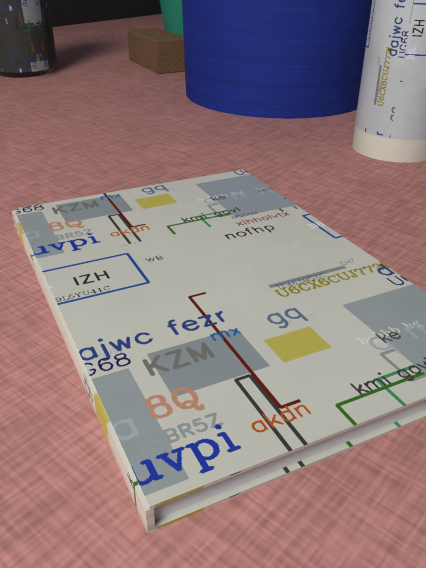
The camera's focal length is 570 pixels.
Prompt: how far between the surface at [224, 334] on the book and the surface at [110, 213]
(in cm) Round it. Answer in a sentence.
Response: In the real scene, the surface at [224, 334] on the book and the surface at [110, 213] are separated by 11cm, point to point.

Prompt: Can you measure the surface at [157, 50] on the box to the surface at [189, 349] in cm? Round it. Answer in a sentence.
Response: Going straight from the surface at [157, 50] on the box to the surface at [189, 349] covers 47cm.

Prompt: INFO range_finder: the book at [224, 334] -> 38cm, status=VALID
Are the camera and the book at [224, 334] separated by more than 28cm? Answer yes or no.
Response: Yes

